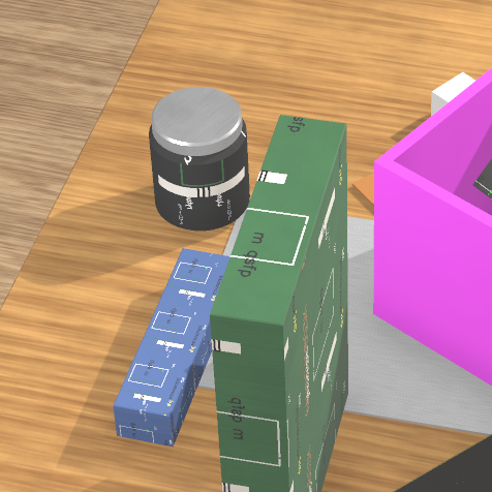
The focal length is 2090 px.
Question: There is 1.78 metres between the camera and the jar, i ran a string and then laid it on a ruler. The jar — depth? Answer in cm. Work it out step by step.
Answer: Depth = 178.0 cm, as given
There's nothing to calculate: the depth is 178.0 cm.
